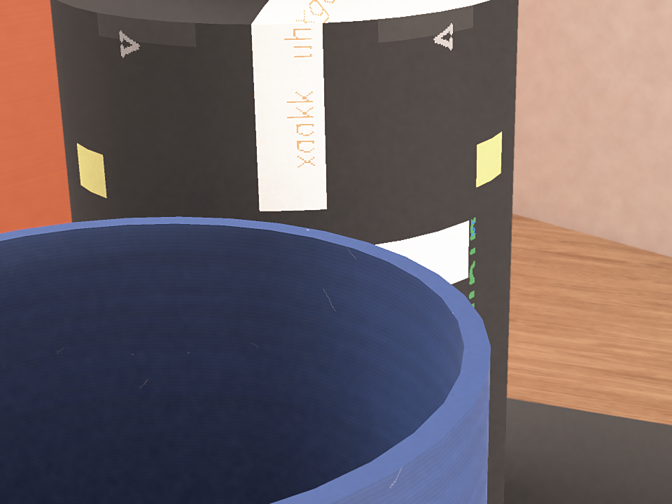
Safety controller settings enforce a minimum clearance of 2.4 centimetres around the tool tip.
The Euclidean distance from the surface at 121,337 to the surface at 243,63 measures 5 centimetres.
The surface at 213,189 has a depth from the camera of 22 centimetres.
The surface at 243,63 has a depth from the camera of 21 centimetres.
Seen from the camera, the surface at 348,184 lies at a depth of 22 centimetres.
